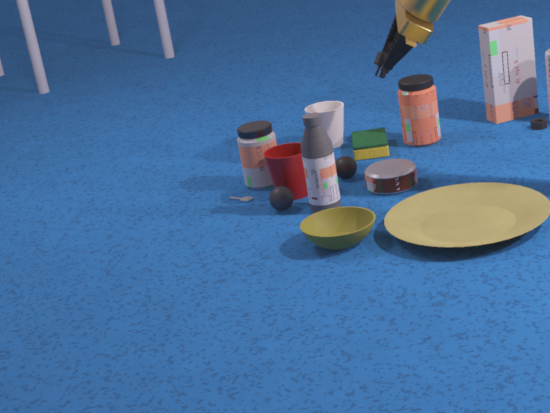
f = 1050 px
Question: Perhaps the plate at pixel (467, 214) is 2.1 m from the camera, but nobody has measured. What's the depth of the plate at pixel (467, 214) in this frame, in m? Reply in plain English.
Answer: About 1.6 m.

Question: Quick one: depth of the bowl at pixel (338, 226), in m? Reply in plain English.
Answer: Estimated at 1.6 m.

